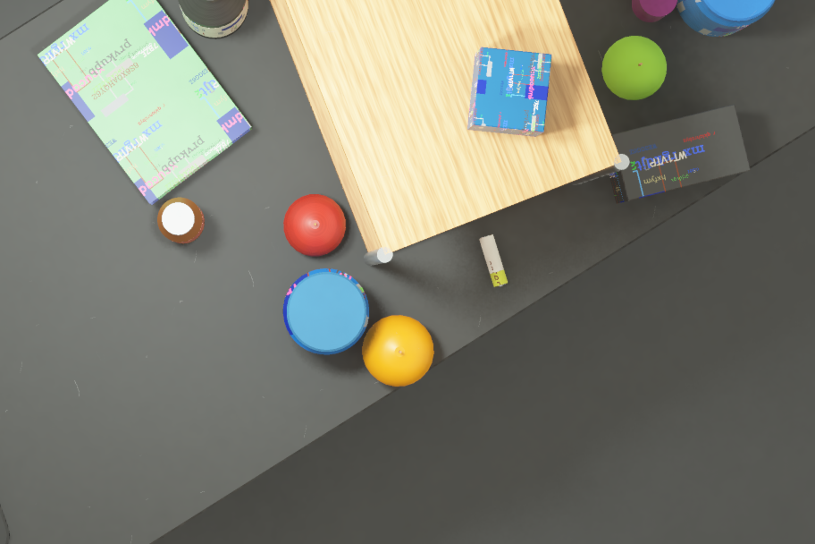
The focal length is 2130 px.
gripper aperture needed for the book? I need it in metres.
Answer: 0.12 m
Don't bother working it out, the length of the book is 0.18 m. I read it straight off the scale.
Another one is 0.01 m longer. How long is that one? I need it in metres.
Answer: 0.19 m
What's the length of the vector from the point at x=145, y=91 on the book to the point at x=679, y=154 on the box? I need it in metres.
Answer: 0.51 m
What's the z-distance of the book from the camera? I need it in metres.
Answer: 2.03 m
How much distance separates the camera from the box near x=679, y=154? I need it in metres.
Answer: 2 m
